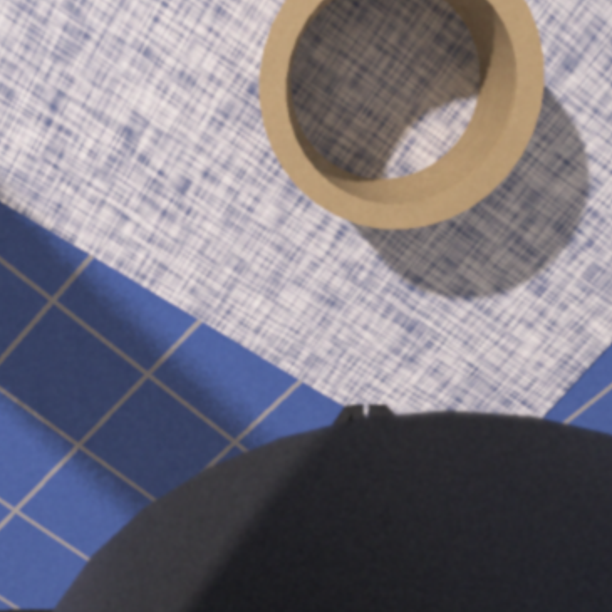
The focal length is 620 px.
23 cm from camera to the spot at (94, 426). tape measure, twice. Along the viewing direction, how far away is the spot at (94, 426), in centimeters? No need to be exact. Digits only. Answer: 23
